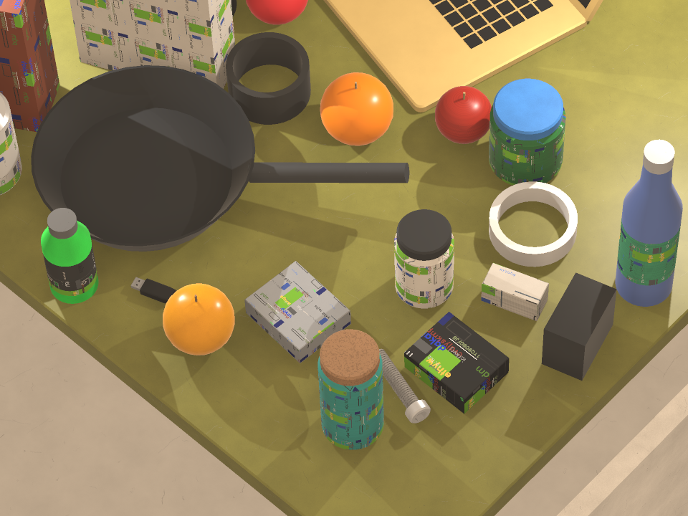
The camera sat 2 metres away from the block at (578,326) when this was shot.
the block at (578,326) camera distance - 2 metres
